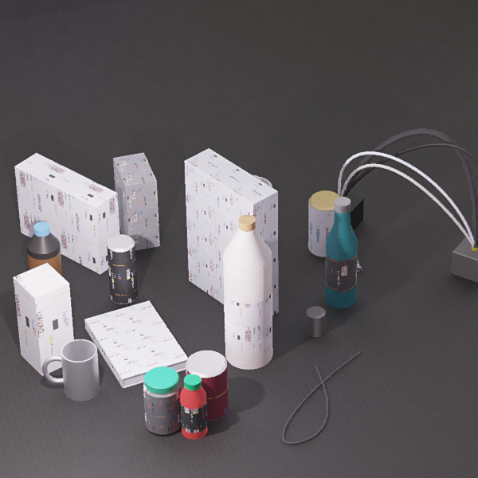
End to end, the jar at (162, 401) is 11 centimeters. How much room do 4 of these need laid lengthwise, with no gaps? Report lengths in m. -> 0.44 meters
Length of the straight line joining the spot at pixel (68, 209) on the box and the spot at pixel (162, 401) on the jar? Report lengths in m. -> roughly 0.5 meters
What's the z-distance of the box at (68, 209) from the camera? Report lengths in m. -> roughly 3.62 meters
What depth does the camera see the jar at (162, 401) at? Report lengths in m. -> roughly 3.26 meters
